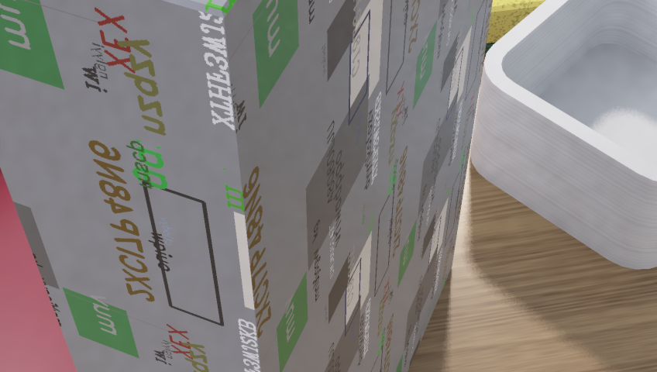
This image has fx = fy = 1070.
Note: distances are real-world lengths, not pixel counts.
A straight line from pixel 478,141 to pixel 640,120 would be 94 mm long.
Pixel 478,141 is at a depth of 522 mm.
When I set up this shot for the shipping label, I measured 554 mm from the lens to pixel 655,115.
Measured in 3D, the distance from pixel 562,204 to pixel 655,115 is 92 mm.
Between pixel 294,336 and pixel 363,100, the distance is 57 mm.
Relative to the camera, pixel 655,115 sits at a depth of 554 mm.
